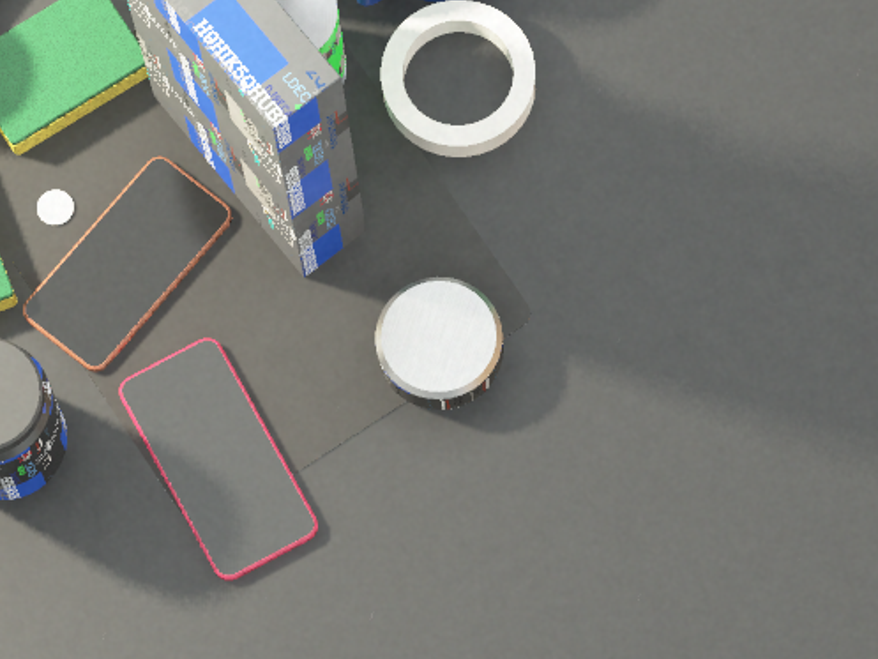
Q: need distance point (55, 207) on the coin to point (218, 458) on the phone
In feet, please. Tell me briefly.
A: It's about 0.7 feet.
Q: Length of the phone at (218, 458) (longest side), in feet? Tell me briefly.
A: 0.5 feet, roughly.
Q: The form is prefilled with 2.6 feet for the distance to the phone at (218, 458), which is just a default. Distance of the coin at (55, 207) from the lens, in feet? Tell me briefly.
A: Roughly 10.6 feet.
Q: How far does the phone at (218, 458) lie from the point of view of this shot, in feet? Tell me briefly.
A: Roughly 10.5 feet.
